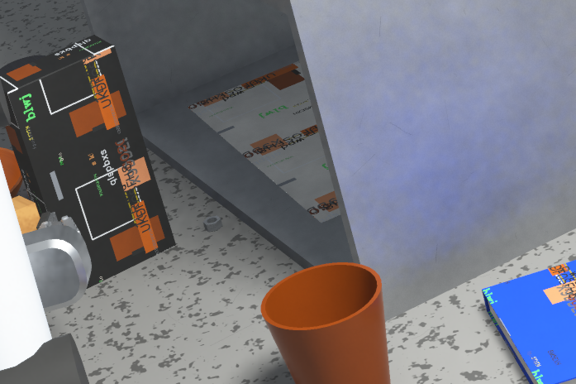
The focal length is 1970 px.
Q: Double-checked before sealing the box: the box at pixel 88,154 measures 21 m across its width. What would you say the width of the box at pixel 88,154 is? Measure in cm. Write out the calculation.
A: 21 m can't be right, so I'll go by the picture.
Depth ≈ 150.9 cm
Edges: (25, 183), (144, 143)
Span in the image = sqrt((144 - 25)^2 + (183 - 143)^2) = 126 px
Physical span = depth * span in the image / focal length = 150.9 * 126 / 1970 = 9.7 cm
